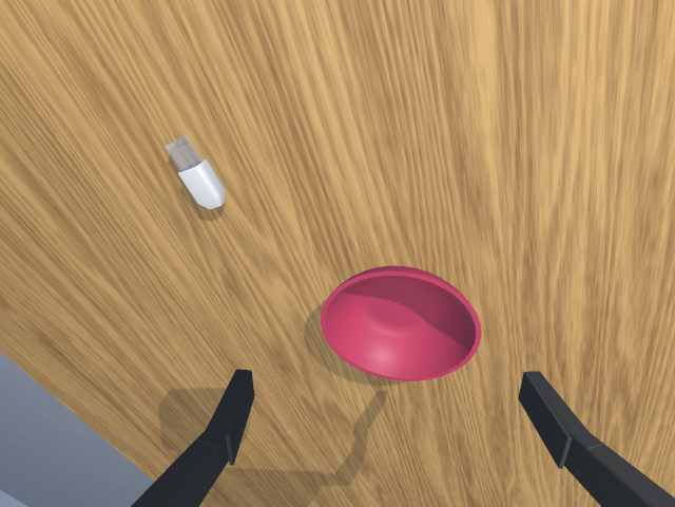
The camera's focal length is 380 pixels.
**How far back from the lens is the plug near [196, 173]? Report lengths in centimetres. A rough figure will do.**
20

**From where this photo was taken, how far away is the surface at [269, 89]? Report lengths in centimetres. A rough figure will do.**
18

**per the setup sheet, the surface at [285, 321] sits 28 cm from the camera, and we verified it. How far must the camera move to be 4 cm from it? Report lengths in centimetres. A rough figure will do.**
24

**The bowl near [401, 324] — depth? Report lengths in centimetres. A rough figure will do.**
25

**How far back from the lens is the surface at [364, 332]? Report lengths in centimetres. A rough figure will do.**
26

